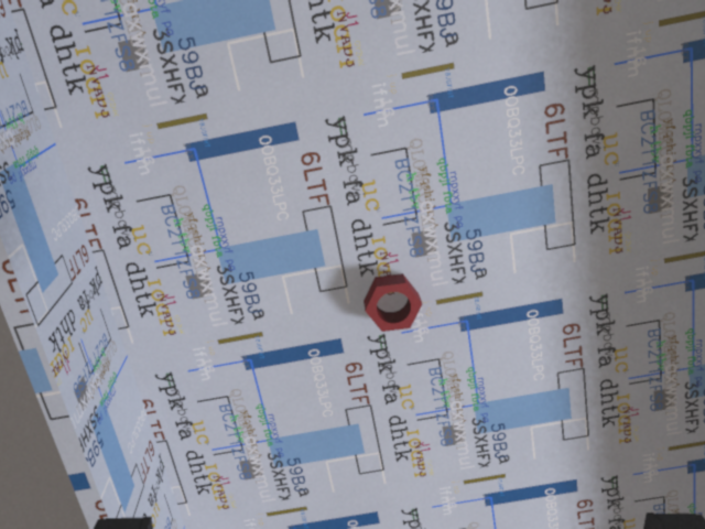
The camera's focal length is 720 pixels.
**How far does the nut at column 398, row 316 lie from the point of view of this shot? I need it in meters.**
0.188

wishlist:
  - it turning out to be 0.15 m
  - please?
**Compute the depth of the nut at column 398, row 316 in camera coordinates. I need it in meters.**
0.188

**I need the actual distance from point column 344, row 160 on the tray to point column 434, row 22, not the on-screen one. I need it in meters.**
0.038

